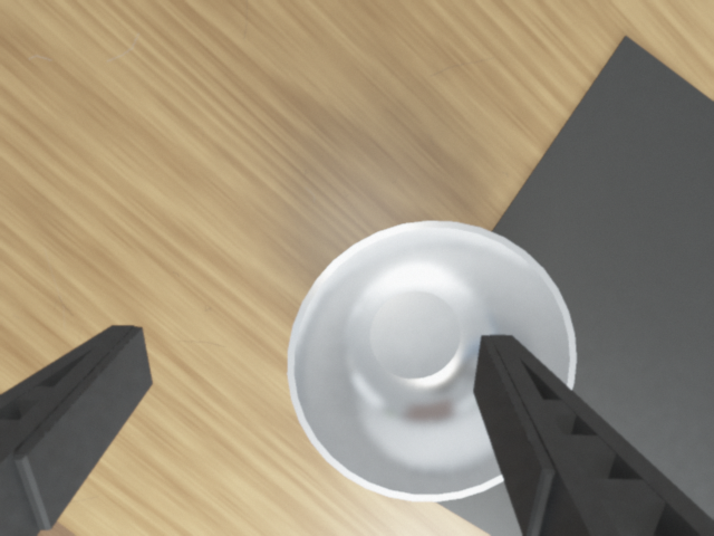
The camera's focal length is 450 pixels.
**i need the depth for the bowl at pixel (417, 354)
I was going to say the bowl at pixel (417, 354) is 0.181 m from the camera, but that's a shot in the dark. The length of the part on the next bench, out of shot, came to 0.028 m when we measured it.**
I'd say 0.263 m.

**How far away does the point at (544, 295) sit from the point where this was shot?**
That's 0.215 m.

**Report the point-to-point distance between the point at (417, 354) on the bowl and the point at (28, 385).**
About 0.21 m, straight-line.

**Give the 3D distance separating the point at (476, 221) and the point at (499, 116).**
It's about 0.059 m.

